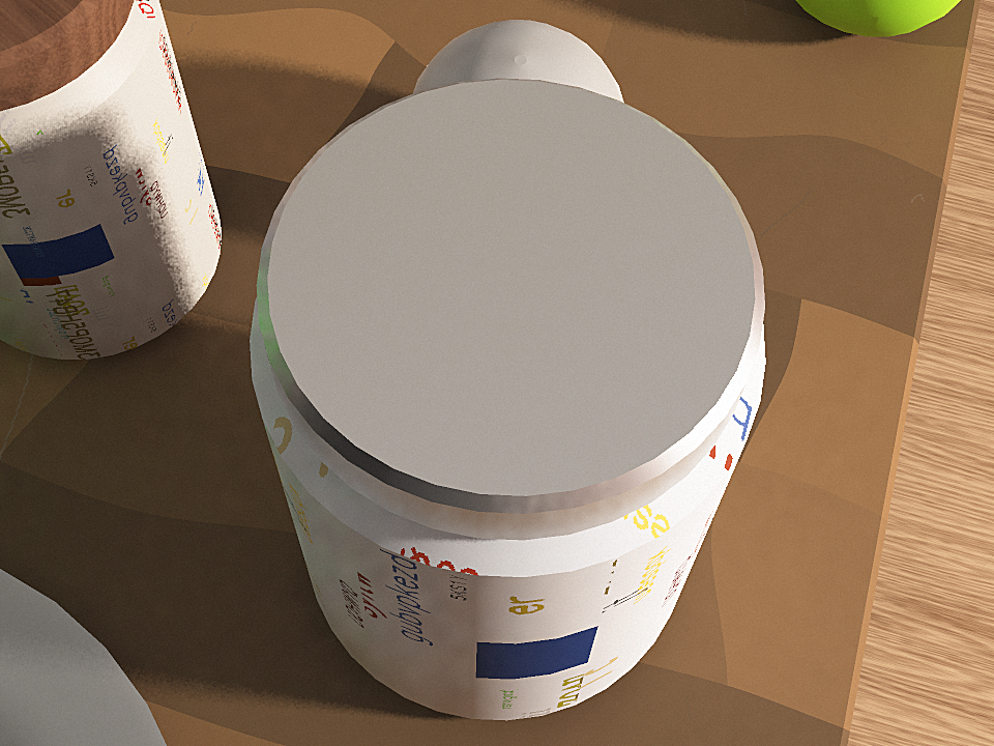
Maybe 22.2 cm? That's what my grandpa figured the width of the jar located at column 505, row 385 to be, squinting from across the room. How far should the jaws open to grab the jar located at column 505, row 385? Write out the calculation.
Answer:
Distance from the camera ~ 23.0 cm
Edge pixels: (257, 398), (760, 398)
Apparent span = 760 - 257 = 503 px
Focal length ~ 1360 px
Actual span = distance from the camera * apparent span / focal length = 23.0 * 503 / 1360 = 8.5 cm
